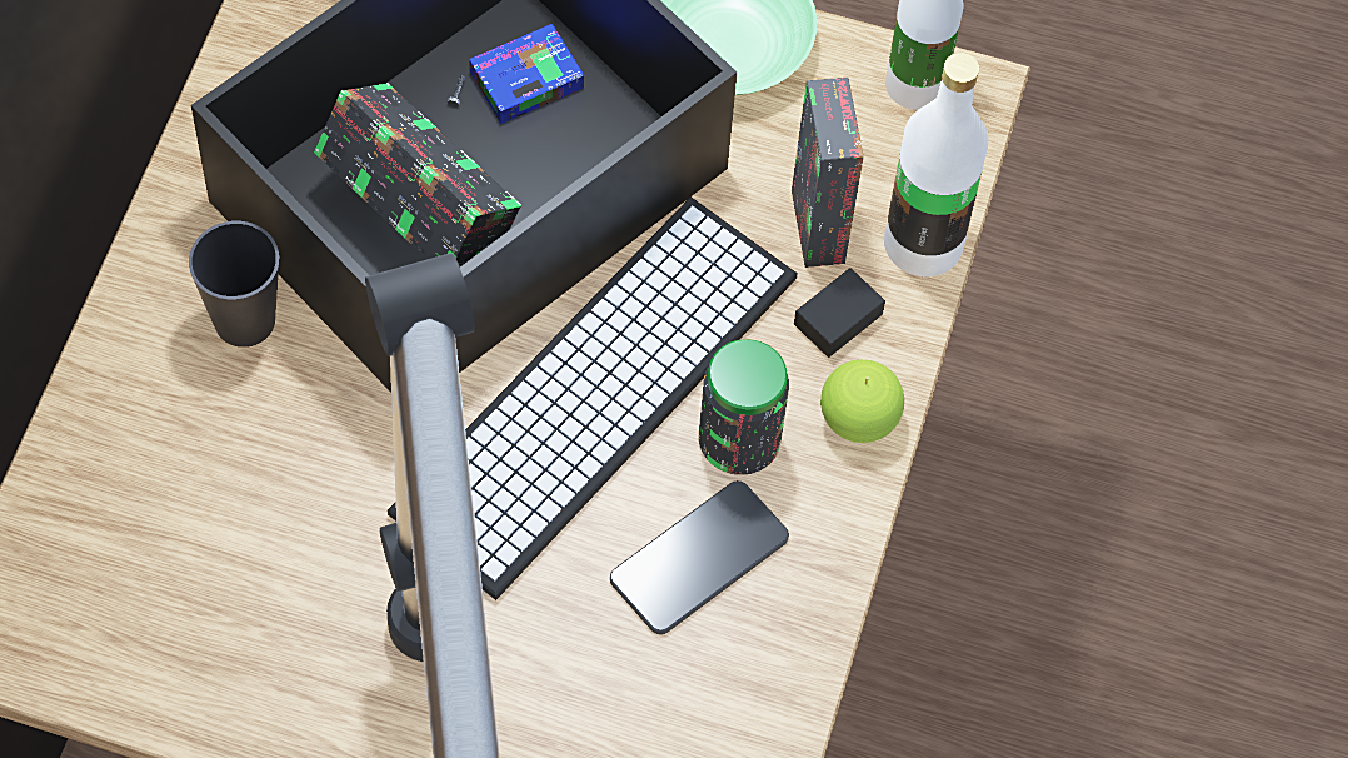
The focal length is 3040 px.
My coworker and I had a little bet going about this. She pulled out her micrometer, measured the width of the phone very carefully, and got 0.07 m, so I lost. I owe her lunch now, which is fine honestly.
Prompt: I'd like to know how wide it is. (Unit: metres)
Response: 0.07 m, as you mentioned.

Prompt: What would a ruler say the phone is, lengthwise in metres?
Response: 0.15 m end to end.

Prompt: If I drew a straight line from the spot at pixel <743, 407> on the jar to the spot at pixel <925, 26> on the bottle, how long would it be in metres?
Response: It comes to 0.41 m.

